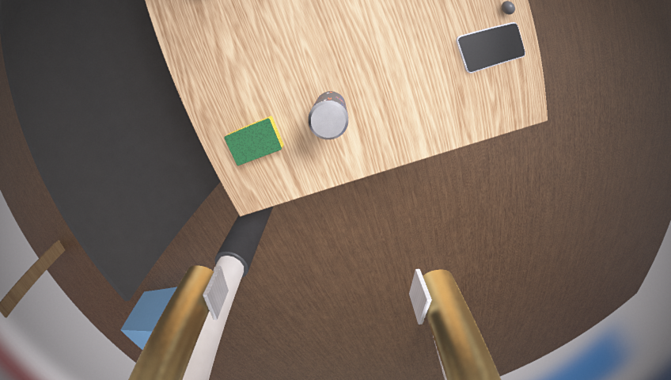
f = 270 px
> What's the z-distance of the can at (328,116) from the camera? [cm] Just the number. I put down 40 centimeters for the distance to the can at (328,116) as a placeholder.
33.2
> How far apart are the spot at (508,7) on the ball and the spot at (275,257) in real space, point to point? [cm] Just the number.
169.7
